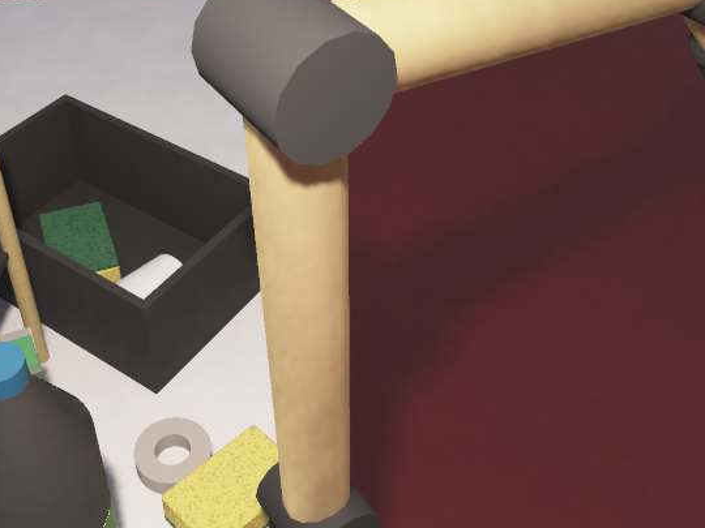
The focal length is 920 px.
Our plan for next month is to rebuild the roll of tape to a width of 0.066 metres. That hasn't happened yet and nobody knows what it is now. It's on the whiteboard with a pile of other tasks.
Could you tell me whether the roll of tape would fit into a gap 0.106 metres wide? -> yes
